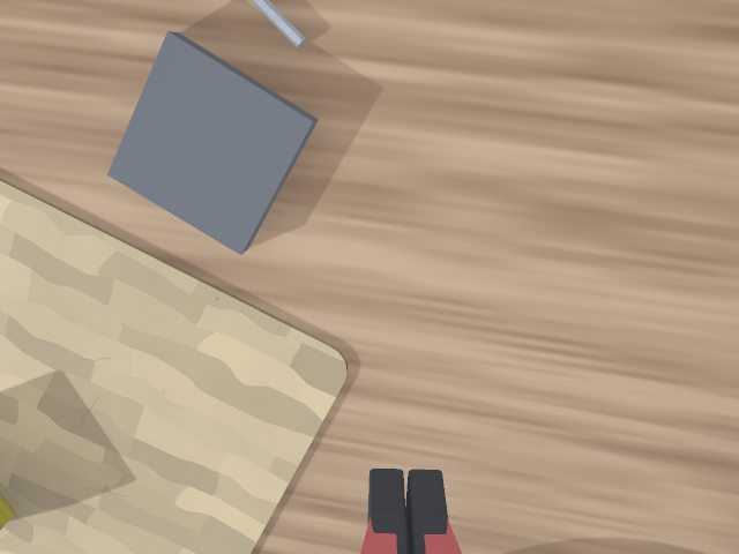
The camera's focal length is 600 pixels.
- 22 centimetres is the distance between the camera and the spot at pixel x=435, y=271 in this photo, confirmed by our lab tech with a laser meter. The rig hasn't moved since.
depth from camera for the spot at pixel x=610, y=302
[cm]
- 21.5 cm
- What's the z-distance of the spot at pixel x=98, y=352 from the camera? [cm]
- 24.8 cm
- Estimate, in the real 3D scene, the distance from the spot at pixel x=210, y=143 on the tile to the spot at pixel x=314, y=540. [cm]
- 17.6 cm
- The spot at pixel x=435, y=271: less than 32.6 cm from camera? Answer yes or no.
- Yes
